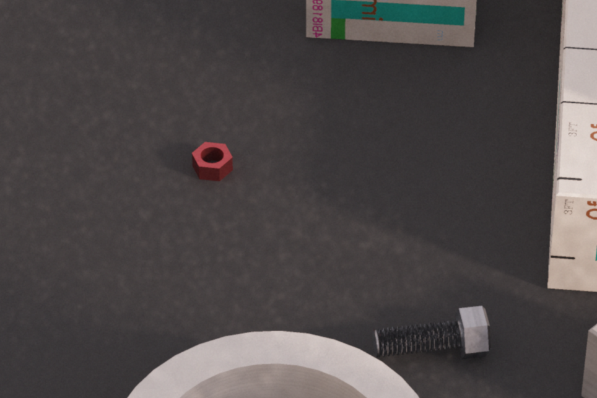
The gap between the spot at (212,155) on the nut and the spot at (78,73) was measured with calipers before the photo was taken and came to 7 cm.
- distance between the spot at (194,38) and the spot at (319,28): 5 cm
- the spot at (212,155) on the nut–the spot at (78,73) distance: 7 cm
